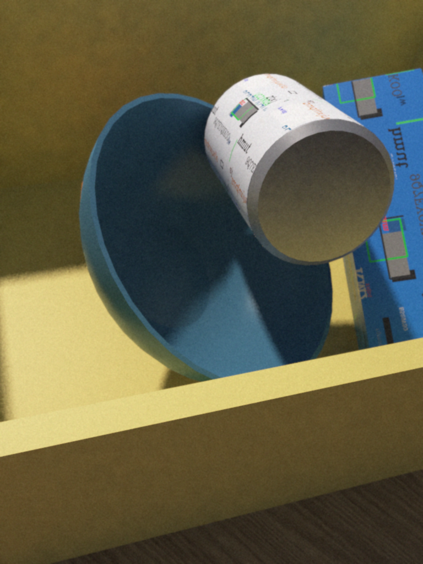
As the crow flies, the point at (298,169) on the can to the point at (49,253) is 249 millimetres.
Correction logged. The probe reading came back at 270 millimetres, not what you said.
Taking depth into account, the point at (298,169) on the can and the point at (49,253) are 270 millimetres apart.
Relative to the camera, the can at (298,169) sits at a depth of 325 millimetres.
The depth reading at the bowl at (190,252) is 454 millimetres.
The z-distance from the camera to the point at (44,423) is 259 millimetres.
